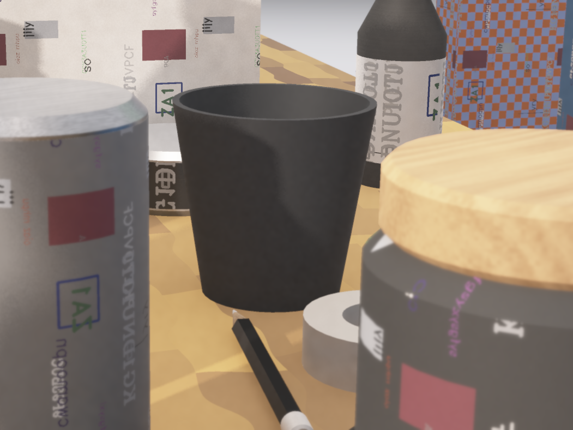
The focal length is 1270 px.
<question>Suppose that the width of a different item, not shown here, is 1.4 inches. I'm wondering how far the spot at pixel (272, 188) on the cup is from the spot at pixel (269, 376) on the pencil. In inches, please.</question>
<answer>3.7</answer>
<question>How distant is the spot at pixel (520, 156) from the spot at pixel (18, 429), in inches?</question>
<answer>5.7</answer>
